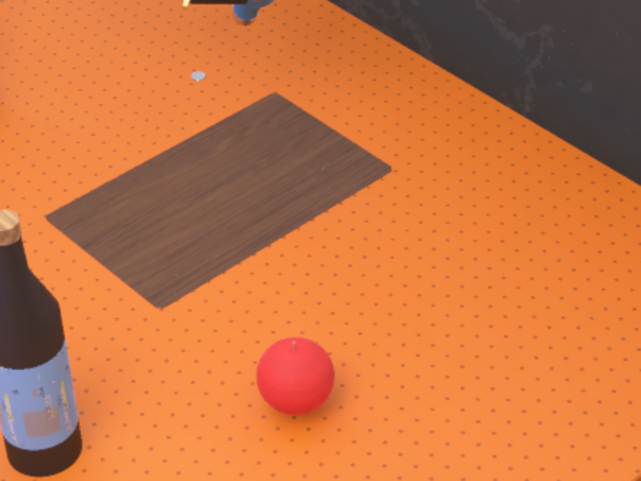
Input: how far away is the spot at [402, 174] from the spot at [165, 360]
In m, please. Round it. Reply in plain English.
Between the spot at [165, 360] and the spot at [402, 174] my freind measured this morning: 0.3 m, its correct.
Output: 0.3 m
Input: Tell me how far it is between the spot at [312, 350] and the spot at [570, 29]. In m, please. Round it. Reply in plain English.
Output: It comes to 0.5 m.
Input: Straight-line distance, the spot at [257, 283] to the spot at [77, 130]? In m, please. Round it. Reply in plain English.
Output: It comes to 0.3 m.
